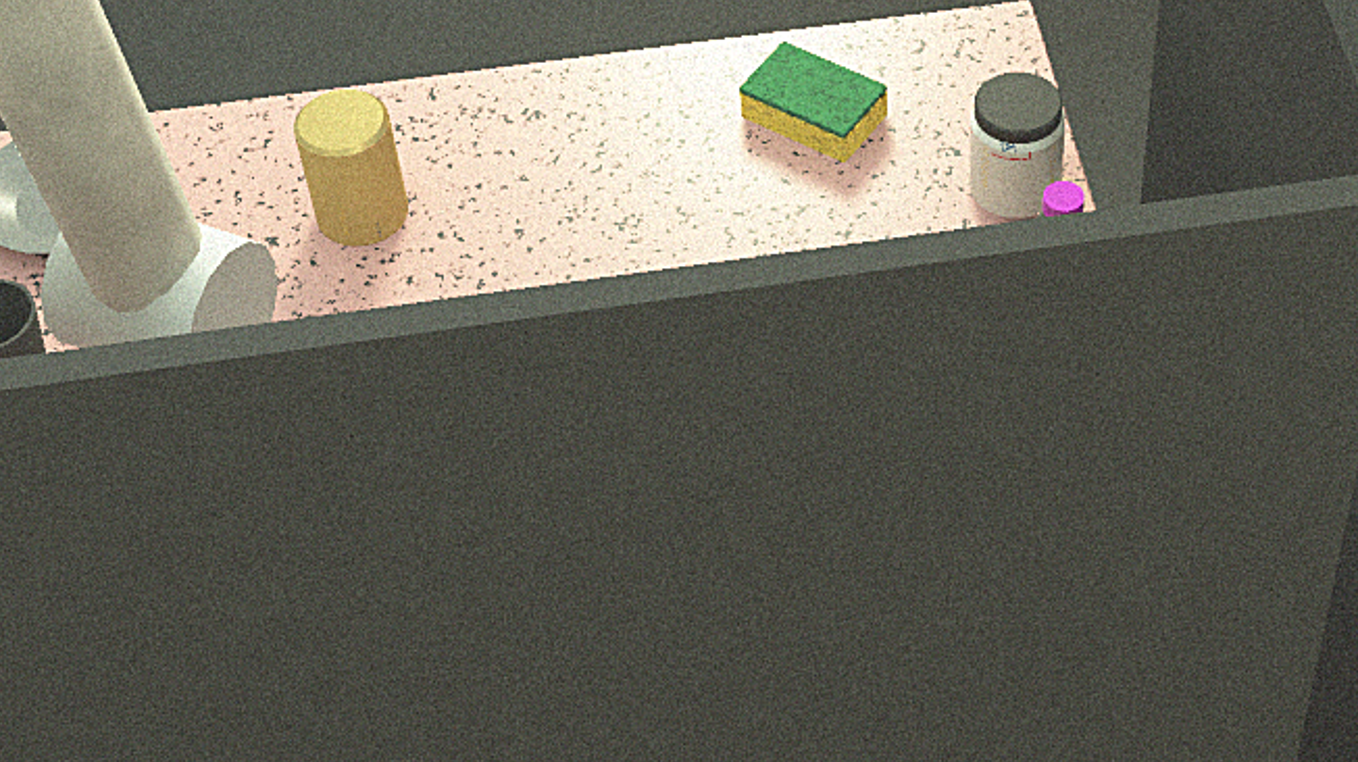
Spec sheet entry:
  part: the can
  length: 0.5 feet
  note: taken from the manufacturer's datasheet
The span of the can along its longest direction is 0.5 feet.
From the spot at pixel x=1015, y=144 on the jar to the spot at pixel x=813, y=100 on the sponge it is 0.8 feet.
